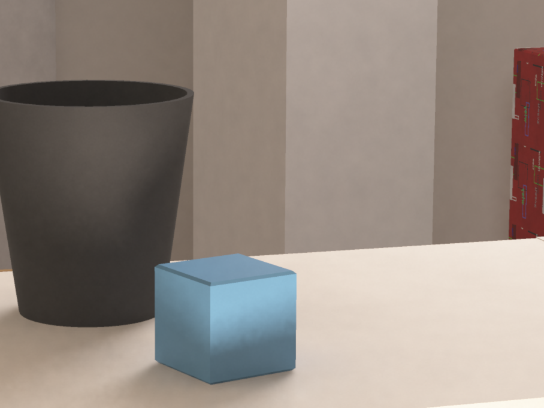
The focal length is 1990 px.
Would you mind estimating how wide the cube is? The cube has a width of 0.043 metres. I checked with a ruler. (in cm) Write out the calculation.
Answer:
Physical size = 4.3 cm, as given
There's nothing to calculate: the width is 4.3 cm.
